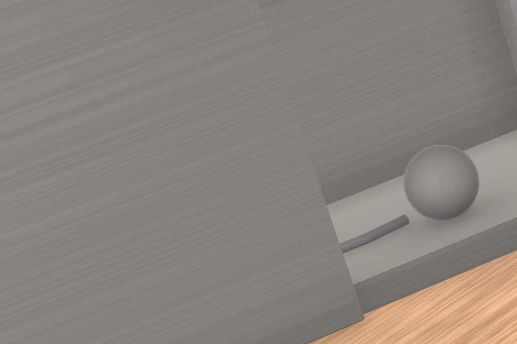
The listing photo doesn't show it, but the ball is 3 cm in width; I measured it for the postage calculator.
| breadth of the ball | 3 cm |
